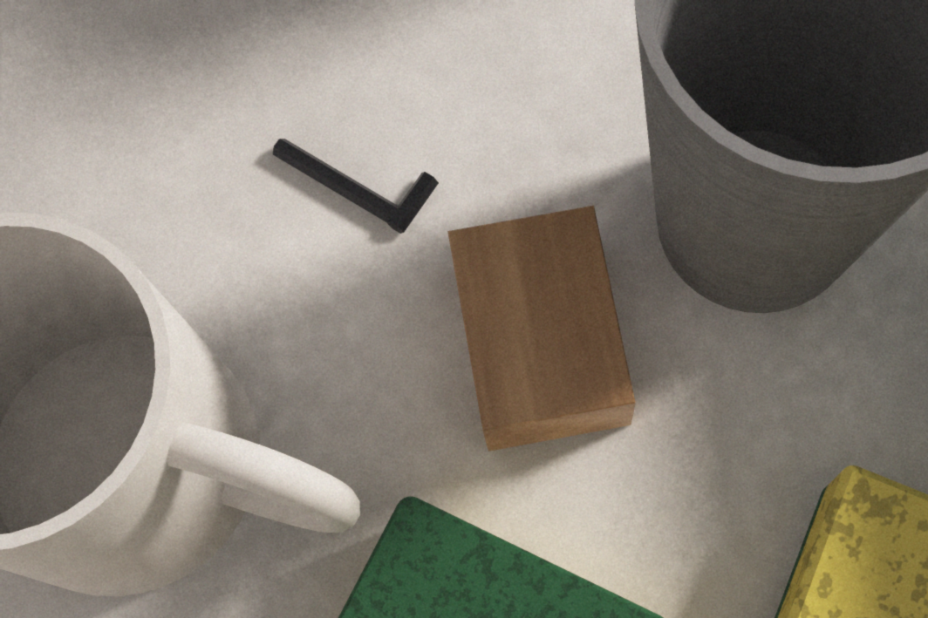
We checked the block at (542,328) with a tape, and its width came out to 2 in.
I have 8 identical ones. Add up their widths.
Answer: 16 in.
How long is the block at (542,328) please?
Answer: About 3 in.
